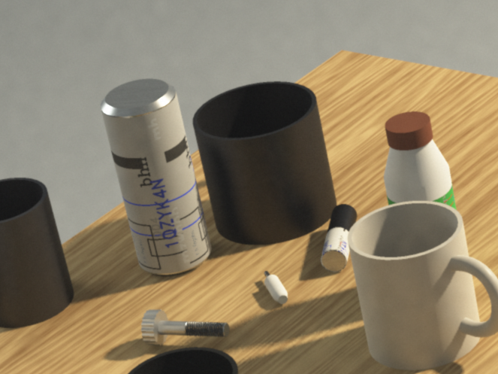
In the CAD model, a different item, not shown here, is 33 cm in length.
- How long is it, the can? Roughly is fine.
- 14 cm
